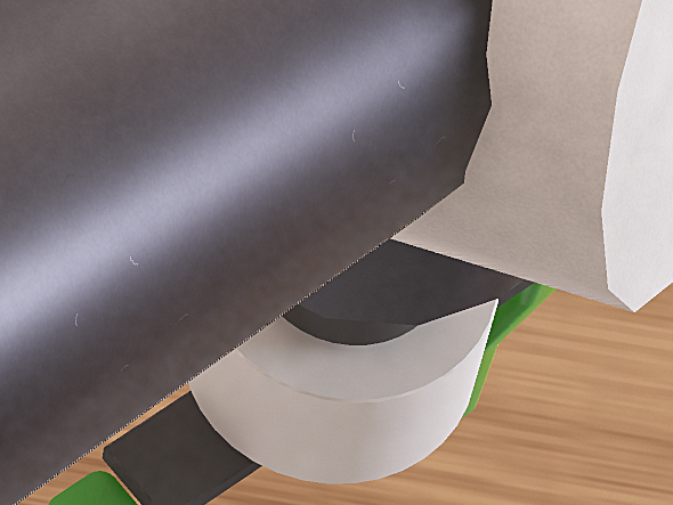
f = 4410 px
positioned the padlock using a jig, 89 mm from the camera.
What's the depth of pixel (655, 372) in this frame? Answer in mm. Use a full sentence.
The z-distance from the camera to pixel (655, 372) is 1504 mm.
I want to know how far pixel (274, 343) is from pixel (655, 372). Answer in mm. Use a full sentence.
As the crow flies, pixel (274, 343) to pixel (655, 372) is 608 mm.
